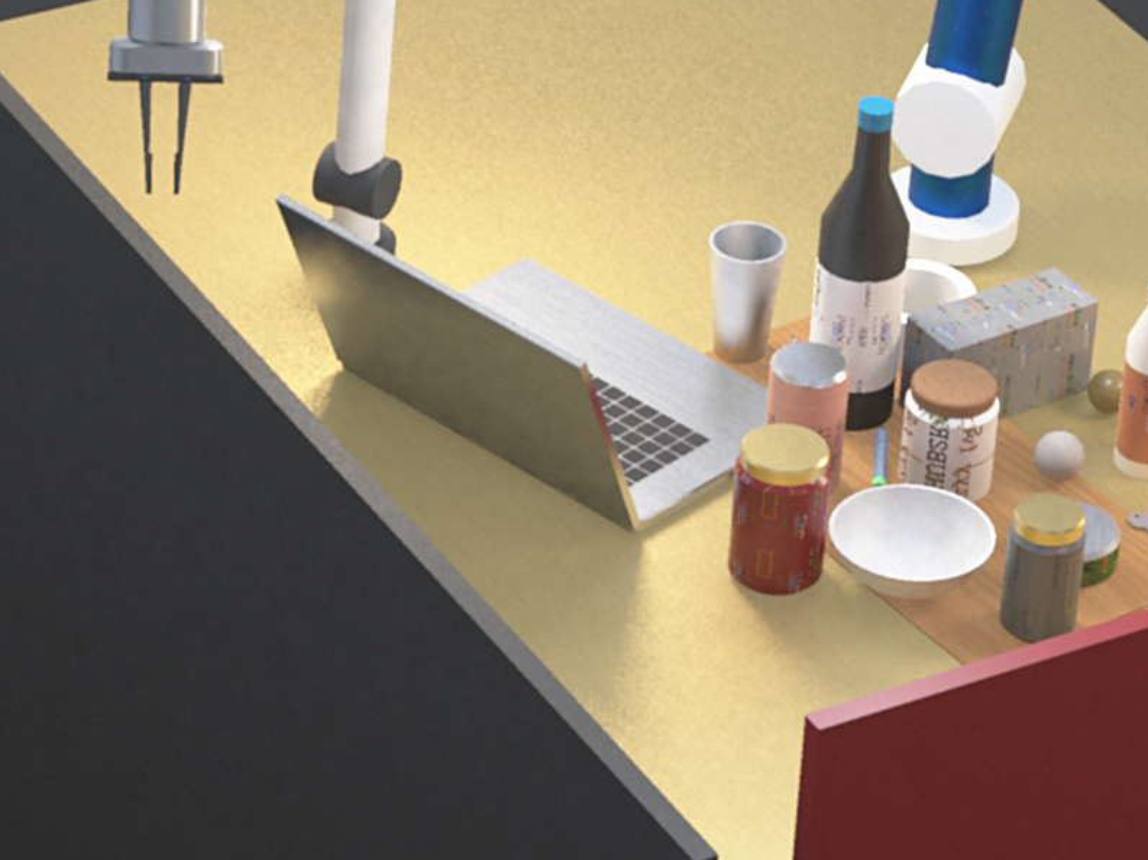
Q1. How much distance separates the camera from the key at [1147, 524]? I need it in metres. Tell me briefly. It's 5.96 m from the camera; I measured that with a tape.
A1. 5.96 m.

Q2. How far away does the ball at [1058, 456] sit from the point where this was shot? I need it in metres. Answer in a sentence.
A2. It's 5.99 m away.

